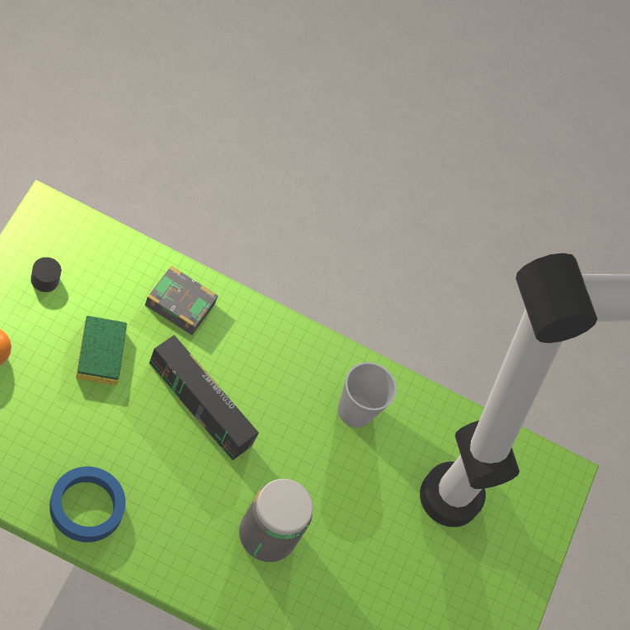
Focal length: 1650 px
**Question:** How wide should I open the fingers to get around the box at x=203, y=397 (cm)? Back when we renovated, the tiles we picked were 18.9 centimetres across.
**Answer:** Around 6 cm

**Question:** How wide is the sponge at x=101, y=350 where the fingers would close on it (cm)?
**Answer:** Around 6 cm

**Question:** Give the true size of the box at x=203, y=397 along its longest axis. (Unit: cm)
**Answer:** Around 20 cm

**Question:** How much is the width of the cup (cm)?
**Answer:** Around 10 cm

